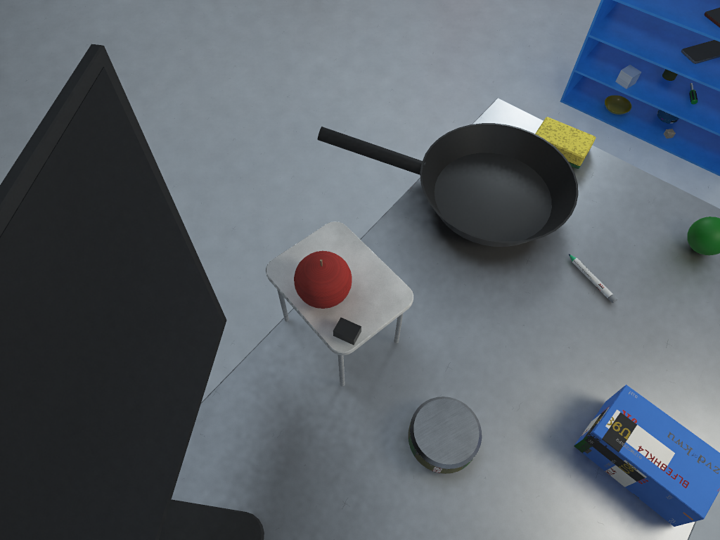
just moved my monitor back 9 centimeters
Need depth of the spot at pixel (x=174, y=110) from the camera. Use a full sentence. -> The camera is separated from the spot at pixel (x=174, y=110) by 196.5 centimeters.
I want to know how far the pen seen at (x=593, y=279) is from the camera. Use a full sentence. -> The pen seen at (x=593, y=279) is at a depth of 78.5 centimeters.
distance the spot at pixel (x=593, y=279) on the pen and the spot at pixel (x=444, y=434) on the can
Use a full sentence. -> From the spot at pixel (x=593, y=279) on the pen to the spot at pixel (x=444, y=434) on the can it is 33 centimeters.
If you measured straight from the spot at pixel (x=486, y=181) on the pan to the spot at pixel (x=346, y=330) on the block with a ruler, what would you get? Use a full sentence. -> From the spot at pixel (x=486, y=181) on the pan to the spot at pixel (x=346, y=330) on the block it is 42.4 centimeters.
